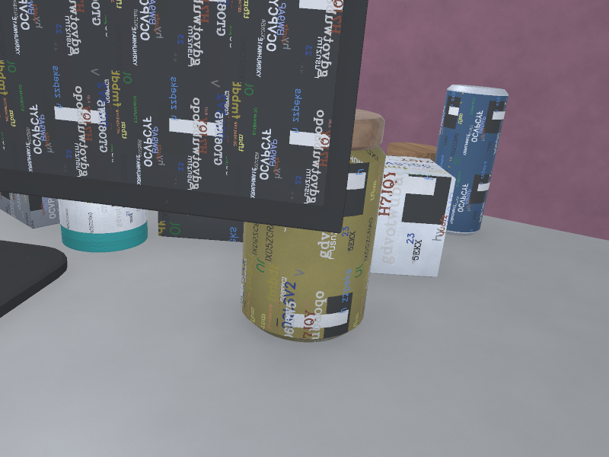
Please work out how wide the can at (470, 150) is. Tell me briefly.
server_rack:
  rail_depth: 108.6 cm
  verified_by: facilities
My estimate is 5.2 cm.
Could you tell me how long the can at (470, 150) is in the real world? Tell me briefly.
About 13.3 cm.
